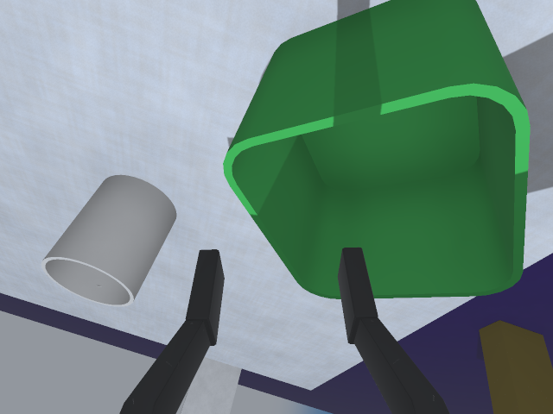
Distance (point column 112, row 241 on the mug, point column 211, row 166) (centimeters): 9.2
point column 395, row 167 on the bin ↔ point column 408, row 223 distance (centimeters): 4
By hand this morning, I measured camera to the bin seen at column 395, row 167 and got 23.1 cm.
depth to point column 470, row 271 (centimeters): 17.8
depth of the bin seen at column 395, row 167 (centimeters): 23.1
